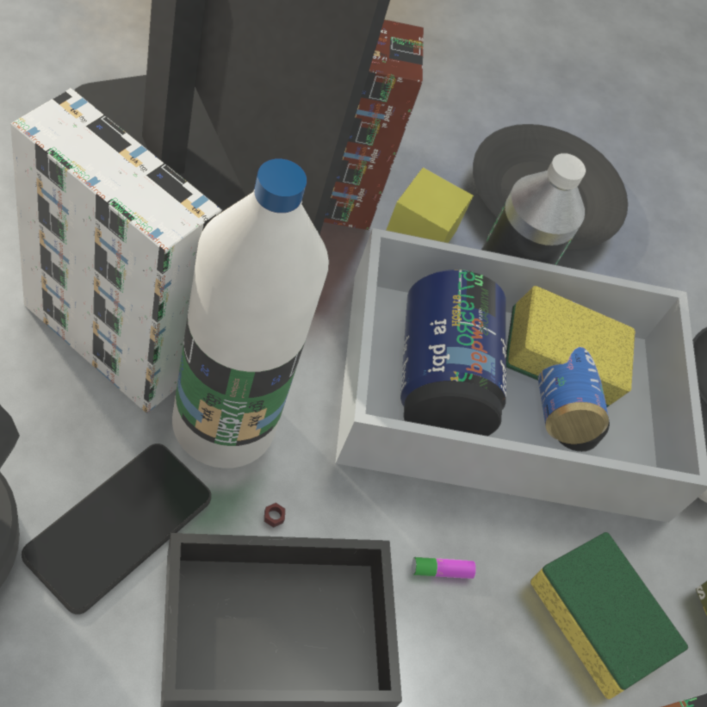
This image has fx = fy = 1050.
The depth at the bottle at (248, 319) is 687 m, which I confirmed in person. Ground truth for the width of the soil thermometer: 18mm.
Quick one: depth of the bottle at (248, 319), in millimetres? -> Roughly 687mm. The 687 m figure must have the wrong number or unit.
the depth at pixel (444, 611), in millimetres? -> about 844mm
